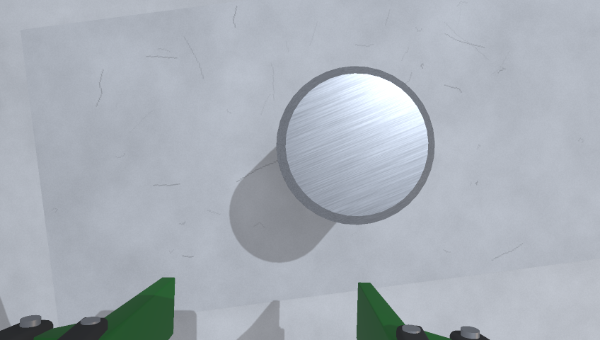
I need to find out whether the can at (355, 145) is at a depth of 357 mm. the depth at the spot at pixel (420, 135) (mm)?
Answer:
roughly 162 mm
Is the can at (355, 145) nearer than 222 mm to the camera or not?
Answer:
yes
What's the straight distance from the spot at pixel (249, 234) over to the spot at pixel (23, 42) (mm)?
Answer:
roughly 211 mm
